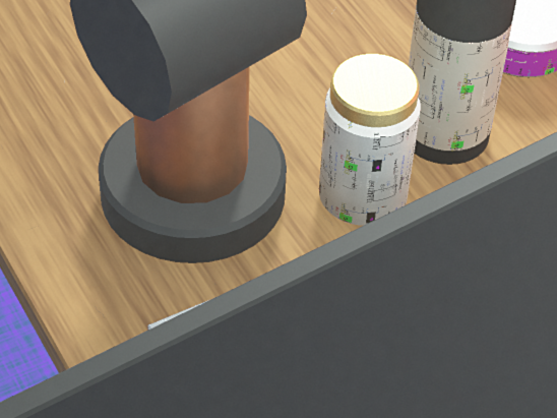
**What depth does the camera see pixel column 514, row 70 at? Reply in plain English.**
Pixel column 514, row 70 sits about 113.6 cm away.

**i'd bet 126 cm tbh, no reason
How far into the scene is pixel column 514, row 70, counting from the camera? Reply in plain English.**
It's 113.6 cm away.

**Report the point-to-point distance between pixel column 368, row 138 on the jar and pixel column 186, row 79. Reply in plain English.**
~15 cm

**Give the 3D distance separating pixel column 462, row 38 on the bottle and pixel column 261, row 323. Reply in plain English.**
~61.6 cm

